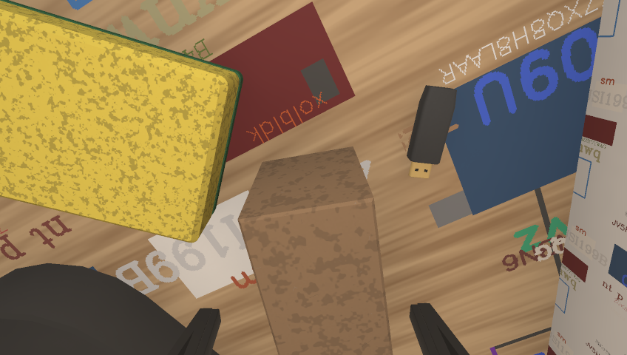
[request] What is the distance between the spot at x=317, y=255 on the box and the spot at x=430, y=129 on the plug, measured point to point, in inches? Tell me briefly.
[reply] Looks like 2.5 in.
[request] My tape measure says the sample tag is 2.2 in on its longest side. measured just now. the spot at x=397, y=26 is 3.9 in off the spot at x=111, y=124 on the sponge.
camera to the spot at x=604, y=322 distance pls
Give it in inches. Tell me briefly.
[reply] 5.1 in.
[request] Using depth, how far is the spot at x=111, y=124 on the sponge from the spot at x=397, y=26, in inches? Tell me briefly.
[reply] Straight line: 3.9 in.
